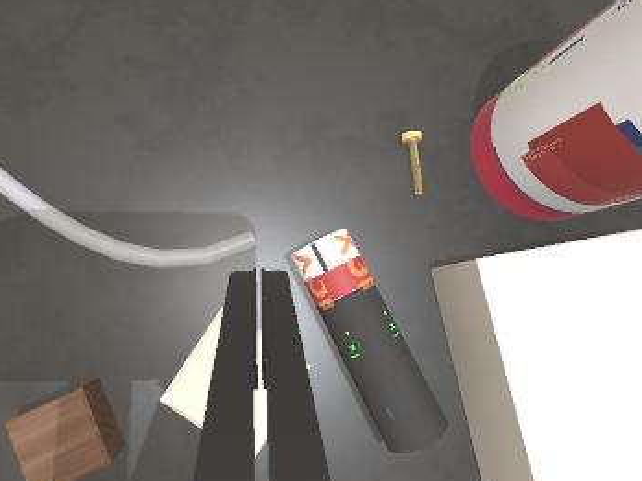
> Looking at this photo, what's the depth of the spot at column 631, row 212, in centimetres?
20.7 cm
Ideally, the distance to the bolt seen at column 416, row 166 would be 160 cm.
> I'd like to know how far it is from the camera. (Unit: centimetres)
18.7 cm
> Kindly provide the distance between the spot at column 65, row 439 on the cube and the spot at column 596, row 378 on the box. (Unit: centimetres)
15.3 cm
